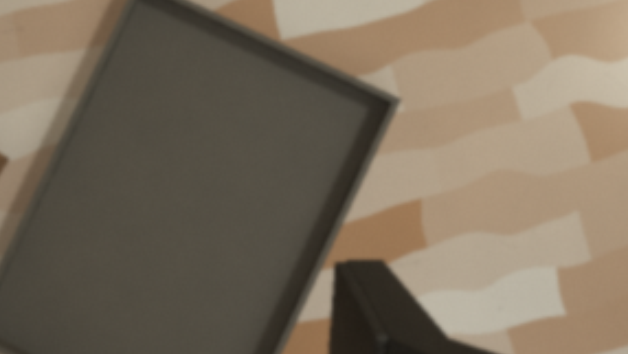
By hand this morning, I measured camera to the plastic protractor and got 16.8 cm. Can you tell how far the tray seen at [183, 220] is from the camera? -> 43.8 cm.
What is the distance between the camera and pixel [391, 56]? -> 45.6 cm.
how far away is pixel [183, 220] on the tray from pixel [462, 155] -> 16.9 cm.
